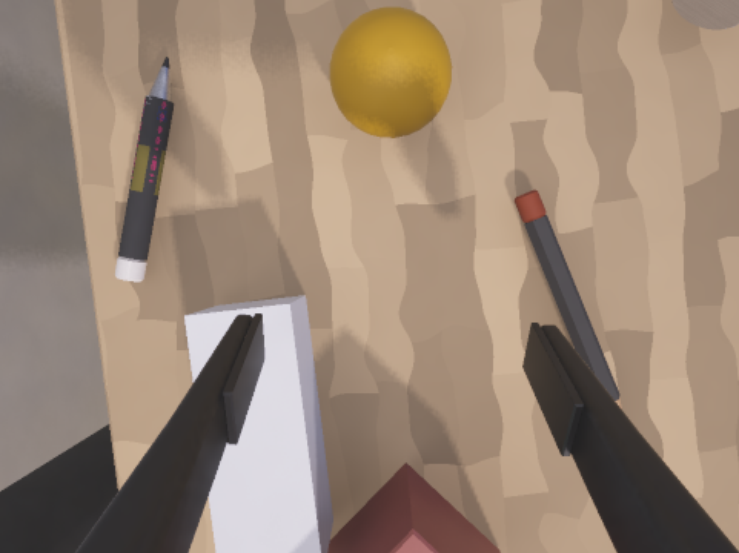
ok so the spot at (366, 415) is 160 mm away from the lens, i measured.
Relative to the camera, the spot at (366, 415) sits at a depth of 160 mm.
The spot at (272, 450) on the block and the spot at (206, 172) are 85 mm apart.
